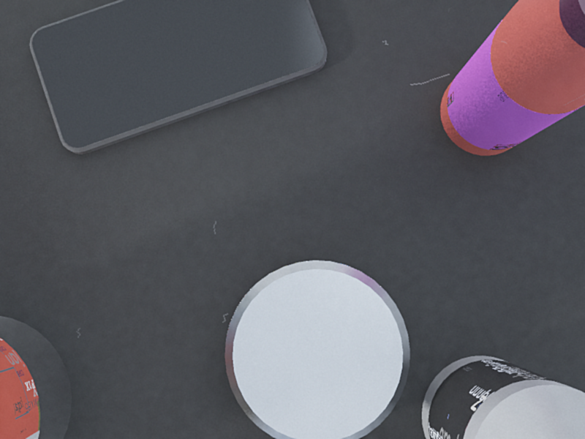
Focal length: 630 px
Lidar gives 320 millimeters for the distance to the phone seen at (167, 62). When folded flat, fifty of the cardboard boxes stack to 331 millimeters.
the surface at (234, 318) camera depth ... 285 millimeters.
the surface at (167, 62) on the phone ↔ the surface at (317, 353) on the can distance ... 163 millimeters.
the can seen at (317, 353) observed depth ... 281 millimeters.
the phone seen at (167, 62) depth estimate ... 320 millimeters.
